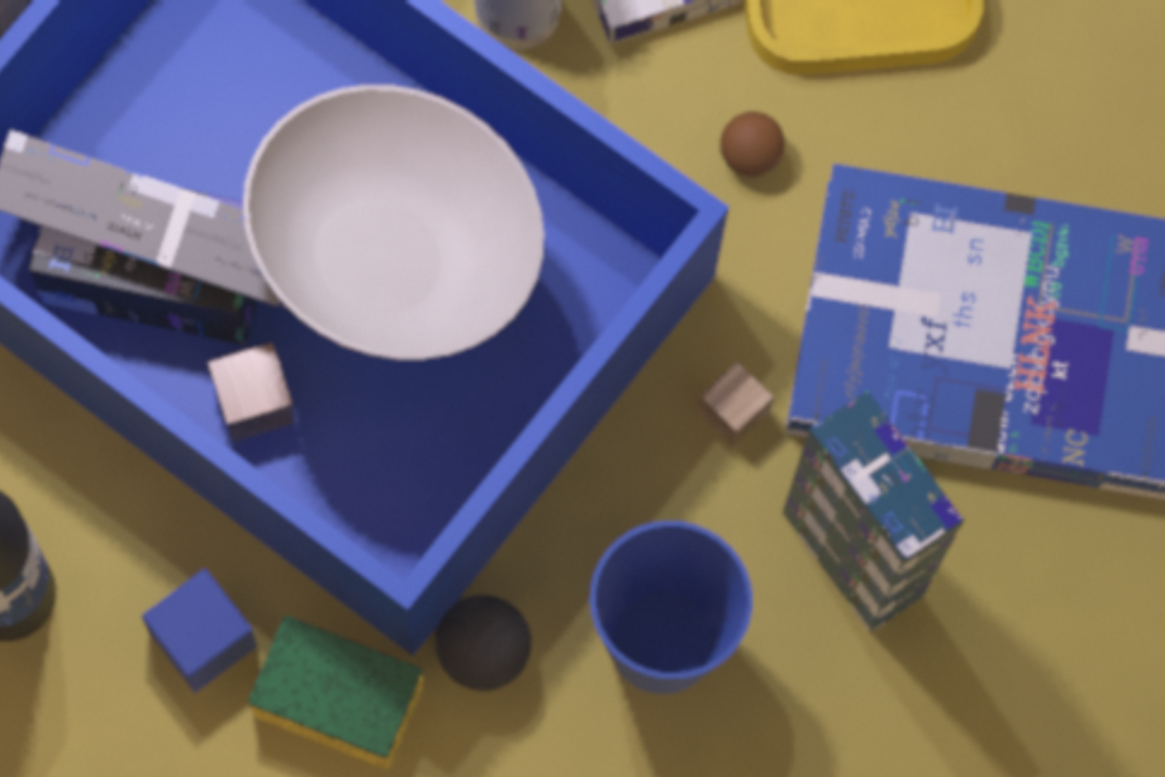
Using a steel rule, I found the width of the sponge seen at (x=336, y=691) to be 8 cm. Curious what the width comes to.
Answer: 8 cm wide.
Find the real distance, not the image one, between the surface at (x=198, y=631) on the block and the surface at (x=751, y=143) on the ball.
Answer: 59 cm
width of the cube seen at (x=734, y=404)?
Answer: 5 cm wide.
